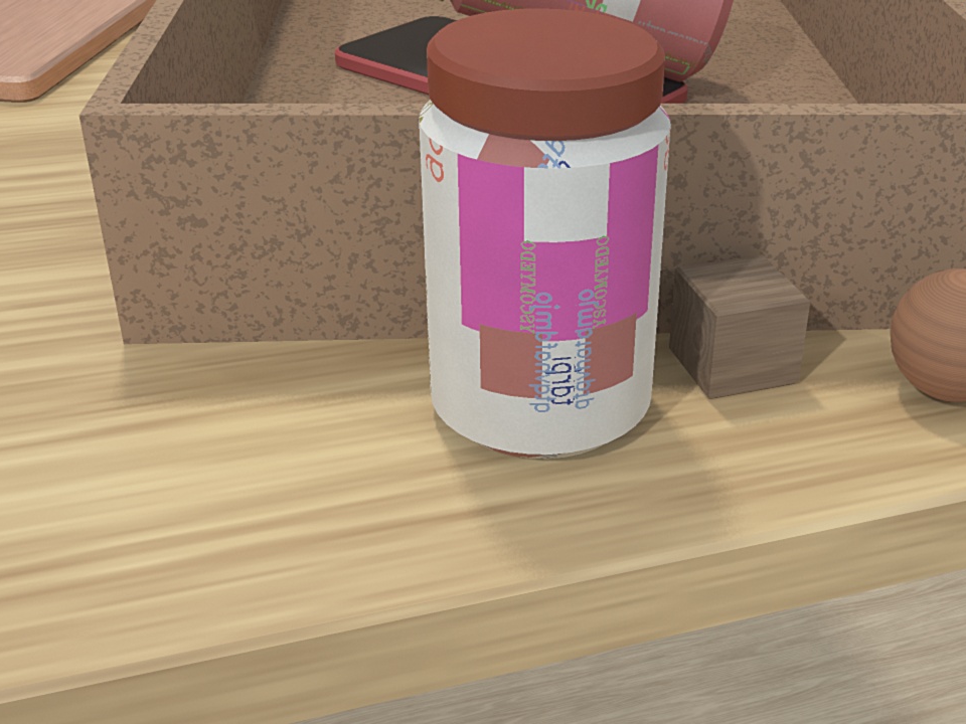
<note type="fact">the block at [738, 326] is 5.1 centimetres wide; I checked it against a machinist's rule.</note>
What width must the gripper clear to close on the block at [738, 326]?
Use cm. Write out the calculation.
Real size: about 5.1 cm (your figure)
Answer: 5.1 cm
